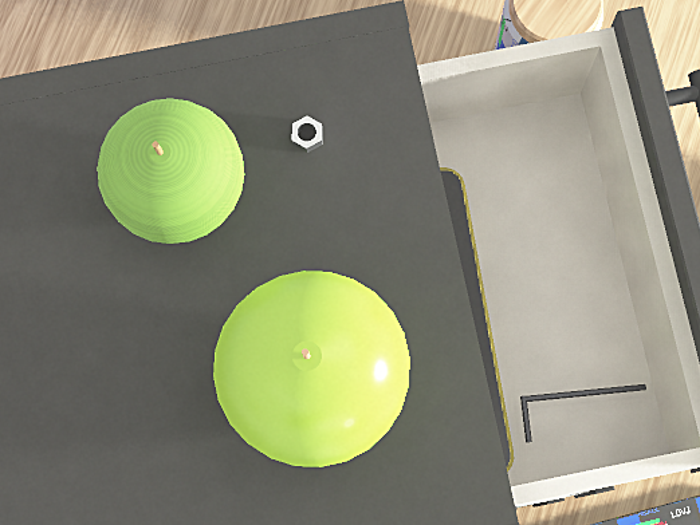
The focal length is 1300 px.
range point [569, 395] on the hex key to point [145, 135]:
25.2 cm
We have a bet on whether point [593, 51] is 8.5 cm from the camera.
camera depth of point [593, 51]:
61.4 cm
